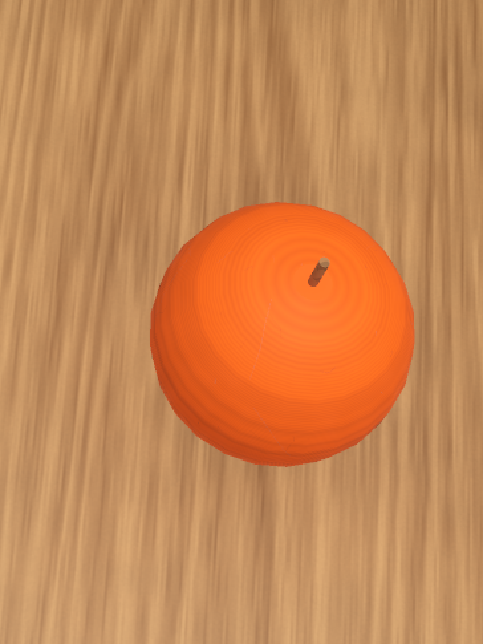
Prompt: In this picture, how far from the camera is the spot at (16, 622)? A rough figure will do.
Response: about 45 centimeters

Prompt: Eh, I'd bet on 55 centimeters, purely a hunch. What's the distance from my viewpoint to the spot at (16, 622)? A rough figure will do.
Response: about 45 centimeters

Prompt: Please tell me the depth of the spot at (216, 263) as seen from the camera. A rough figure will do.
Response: about 44 centimeters

